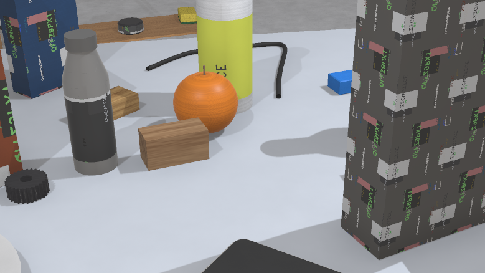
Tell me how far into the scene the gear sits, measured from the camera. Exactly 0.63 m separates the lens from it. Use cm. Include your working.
Distance = 63.0 cm (given)
There's nothing to calculate: the depth is 63.0 cm.
